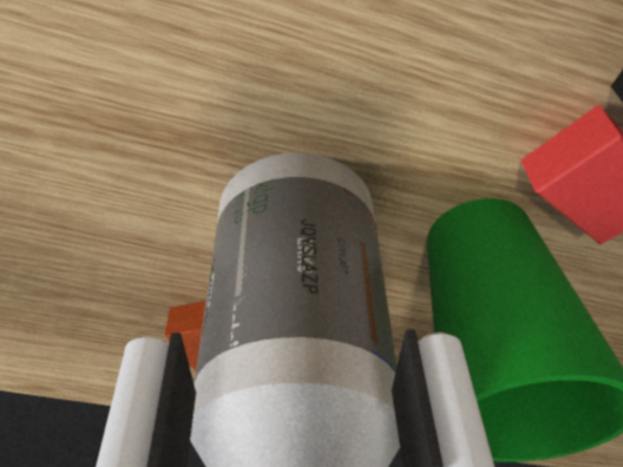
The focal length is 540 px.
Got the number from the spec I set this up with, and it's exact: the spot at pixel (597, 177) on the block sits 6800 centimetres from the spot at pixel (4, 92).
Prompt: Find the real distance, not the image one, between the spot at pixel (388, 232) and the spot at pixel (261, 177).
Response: Approximately 7.1 centimetres

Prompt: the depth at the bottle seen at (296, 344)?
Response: Approximately 15.5 centimetres

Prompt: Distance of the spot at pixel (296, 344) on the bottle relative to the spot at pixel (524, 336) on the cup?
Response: Approximately 7.8 centimetres

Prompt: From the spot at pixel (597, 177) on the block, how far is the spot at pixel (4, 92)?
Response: That 6800 centimetres doesn't fit this picture. I'd estimate 21.9 centimetres.

